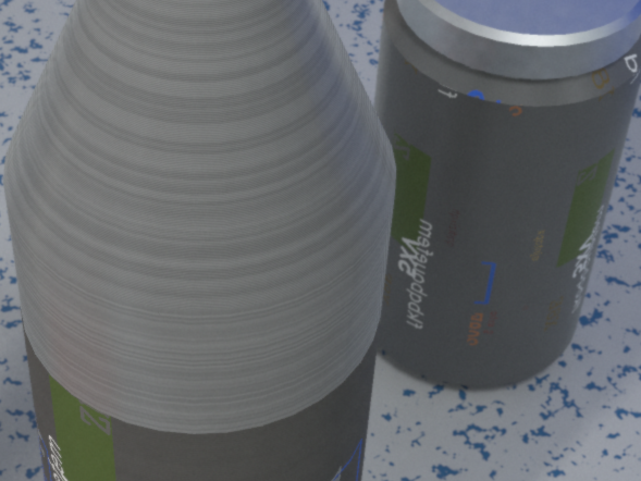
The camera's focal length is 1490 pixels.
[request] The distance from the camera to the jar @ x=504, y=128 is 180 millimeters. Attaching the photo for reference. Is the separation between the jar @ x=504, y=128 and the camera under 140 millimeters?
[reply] no
